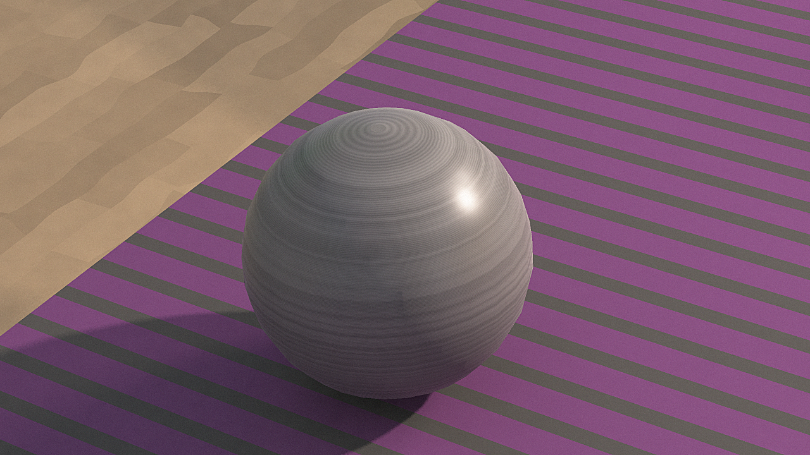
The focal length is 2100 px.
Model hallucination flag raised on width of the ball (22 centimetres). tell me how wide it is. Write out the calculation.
Distance from the camera ~ 47.1 cm
Edge pixels: (258, 189), (517, 318)
Apparent size = sqrt((517 - 258)**2 + (318 - 189)**2) = 289 px
Actual size = distance from the camera * apparent size / focal length = 47.1 * 289 / 2100 = 6.5 cm
